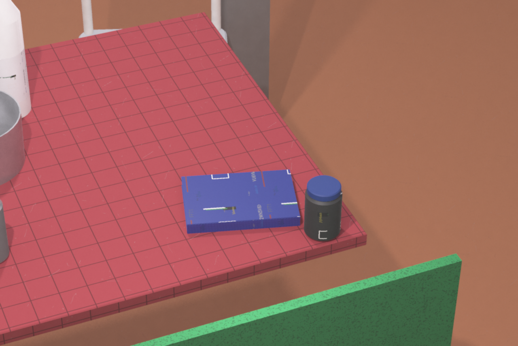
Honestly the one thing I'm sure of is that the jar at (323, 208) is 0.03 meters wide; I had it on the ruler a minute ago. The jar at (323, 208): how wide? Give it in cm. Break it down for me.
Physical size = 3.0 cm (from the question)
There's nothing to calculate: the width is 3.0 cm.
